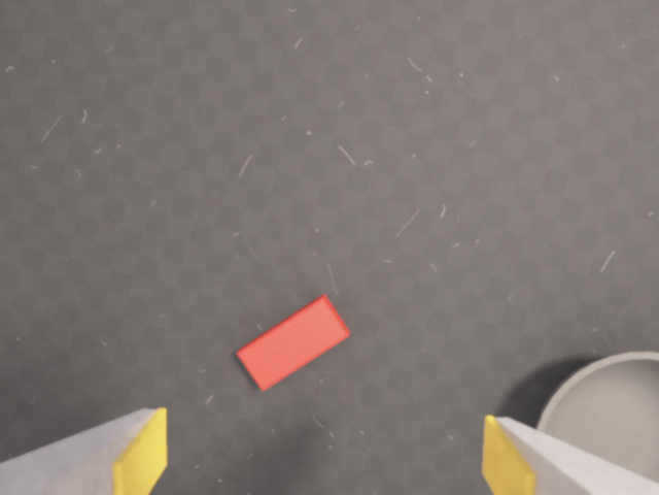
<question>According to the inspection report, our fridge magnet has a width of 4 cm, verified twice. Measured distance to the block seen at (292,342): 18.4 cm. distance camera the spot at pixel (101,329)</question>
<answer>19.6 cm.</answer>
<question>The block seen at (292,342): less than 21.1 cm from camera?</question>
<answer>Yes.</answer>
